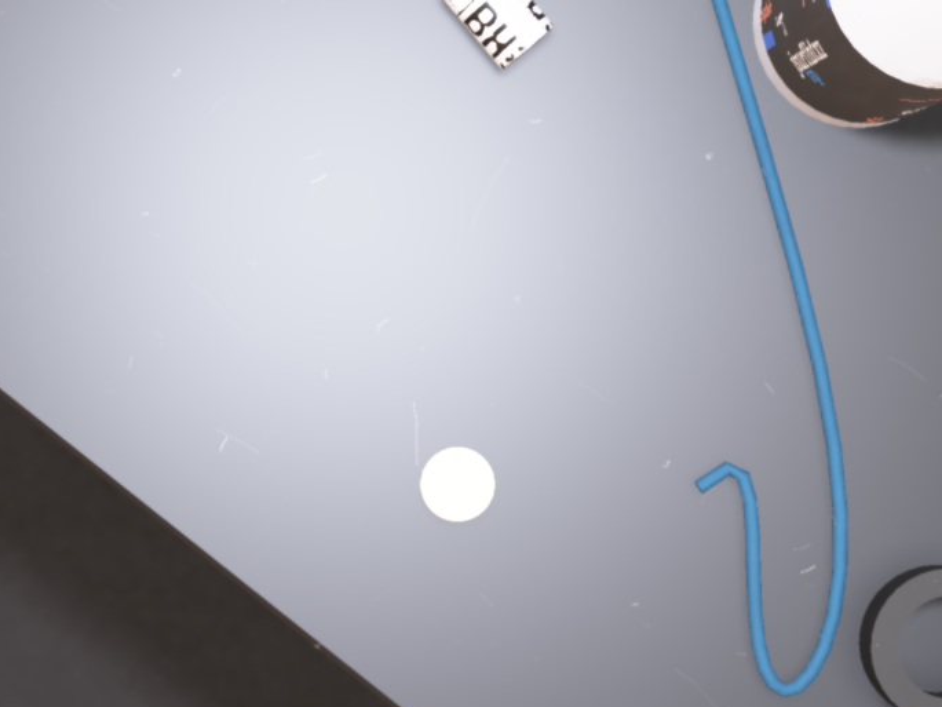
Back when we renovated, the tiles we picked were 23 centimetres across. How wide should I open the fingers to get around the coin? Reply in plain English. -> roughly 2.3 centimetres
